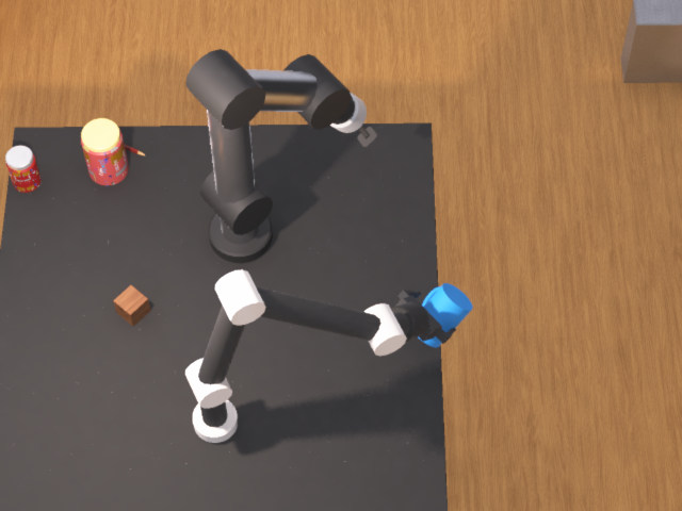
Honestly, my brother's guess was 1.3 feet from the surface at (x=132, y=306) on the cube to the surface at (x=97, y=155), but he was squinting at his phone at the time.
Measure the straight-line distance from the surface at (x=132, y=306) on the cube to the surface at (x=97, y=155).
1.1 feet
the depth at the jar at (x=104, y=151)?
11.6 feet
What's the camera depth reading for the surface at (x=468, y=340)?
14.8 feet
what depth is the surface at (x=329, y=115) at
11 feet
